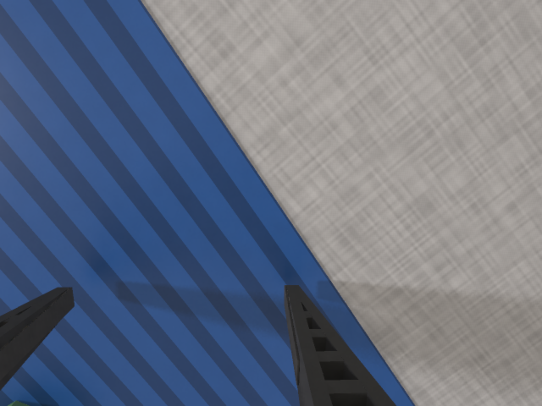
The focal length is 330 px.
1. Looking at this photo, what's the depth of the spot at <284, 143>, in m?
0.107 m
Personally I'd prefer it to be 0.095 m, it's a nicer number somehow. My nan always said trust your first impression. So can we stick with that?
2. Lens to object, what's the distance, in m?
0.107 m
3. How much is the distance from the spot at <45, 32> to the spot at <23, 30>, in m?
0.006 m
